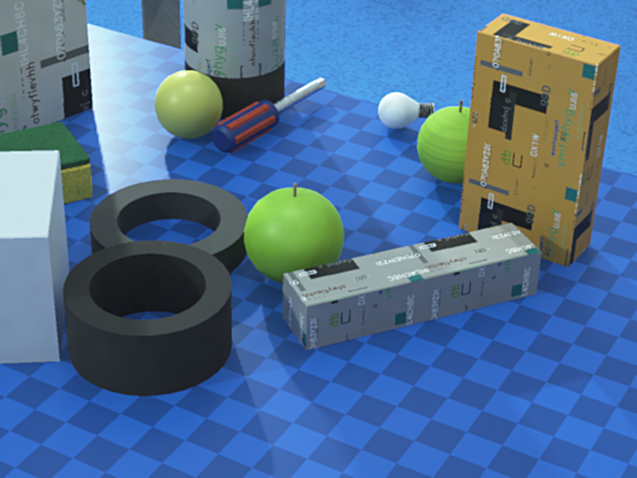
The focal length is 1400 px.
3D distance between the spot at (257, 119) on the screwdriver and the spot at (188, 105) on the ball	0.06 m
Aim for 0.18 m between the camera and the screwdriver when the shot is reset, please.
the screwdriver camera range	1.17 m
